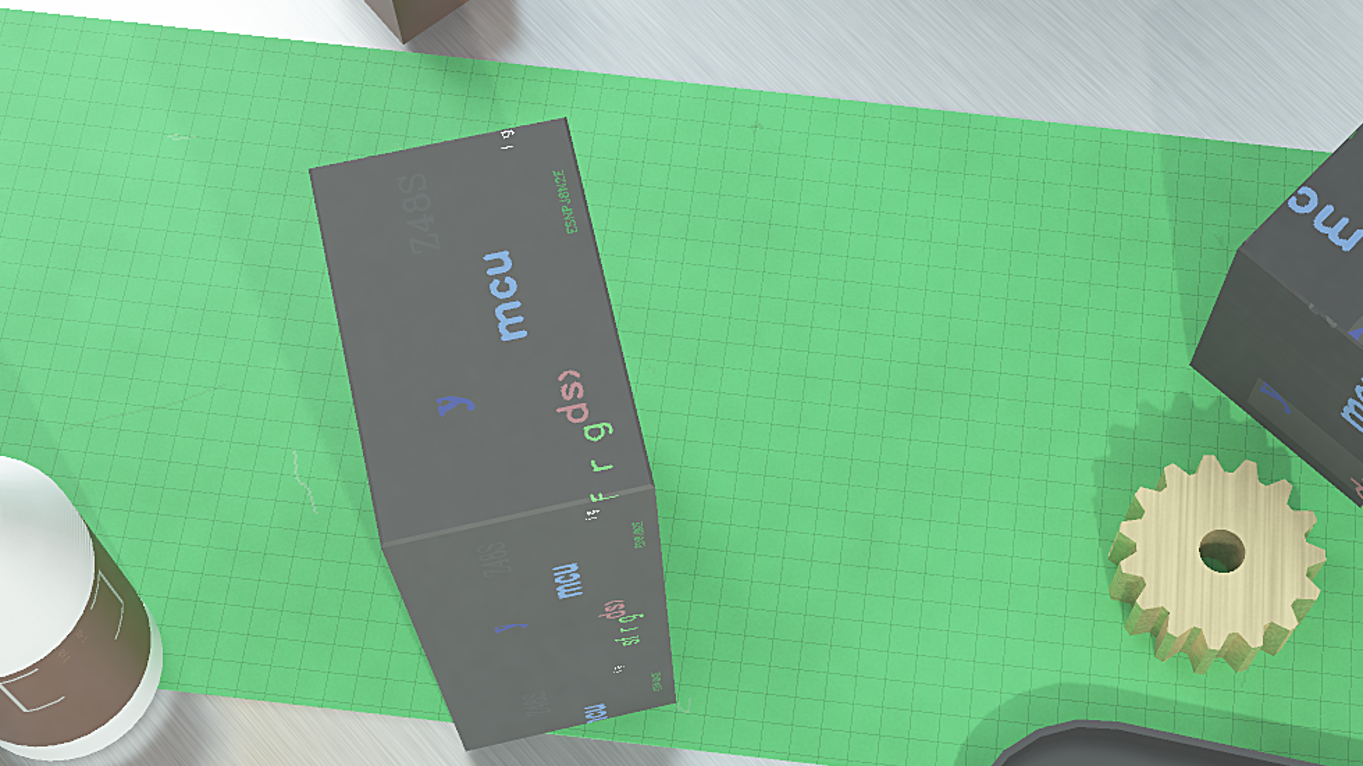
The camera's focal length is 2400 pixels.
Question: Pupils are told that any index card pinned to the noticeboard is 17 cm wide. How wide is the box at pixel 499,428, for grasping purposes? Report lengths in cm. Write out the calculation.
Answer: Depth ≈ 52.3 cm
Edge pixels: (365, 464), (636, 409)
Size in pixels = √((636 − 365)² + (464 − 409)²) = 277 px
True size = depth × size in pixels ÷ focal length = 52.3 × 277 ÷ 2400 = 6.0 cm
